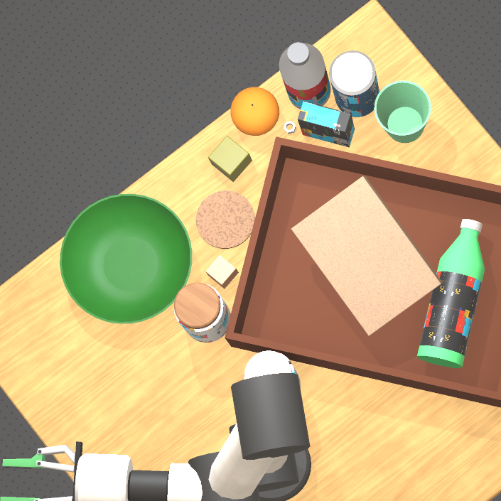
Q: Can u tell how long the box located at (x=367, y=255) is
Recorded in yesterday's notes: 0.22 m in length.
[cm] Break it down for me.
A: Physical size = 22.0 cm (as stated)
So the length is 22.0 cm.
